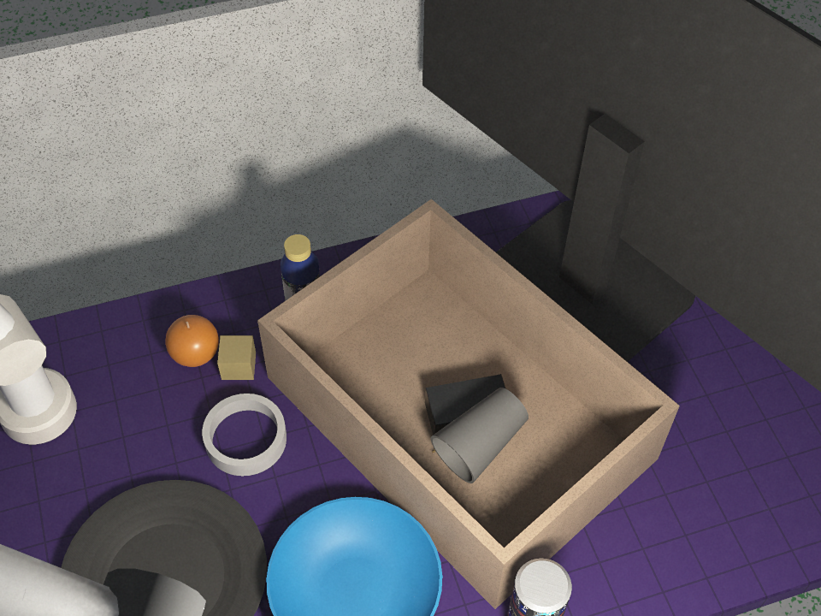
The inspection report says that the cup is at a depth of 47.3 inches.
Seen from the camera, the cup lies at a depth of 47.3 inches.
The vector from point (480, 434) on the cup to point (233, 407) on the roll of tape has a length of 11.6 inches.
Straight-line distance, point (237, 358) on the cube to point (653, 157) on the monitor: 20.4 inches.
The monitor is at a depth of 46.7 inches.
